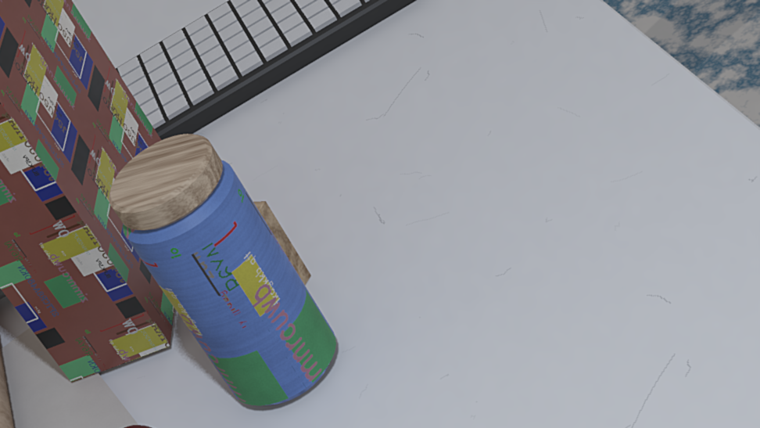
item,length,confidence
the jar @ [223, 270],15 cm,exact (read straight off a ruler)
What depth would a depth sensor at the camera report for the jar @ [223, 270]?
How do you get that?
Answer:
Actual span = 15.0 cm (given)
Endpoints: (143, 150), (307, 390)
Span in the image = √((307 − 143)² + (390 − 150)²) = 291 px
Focal length ≈ 1740 px
Depth = focal length × actual span ÷ span in the image = 1740 × 15.0 ÷ 291 = 89.7 cm
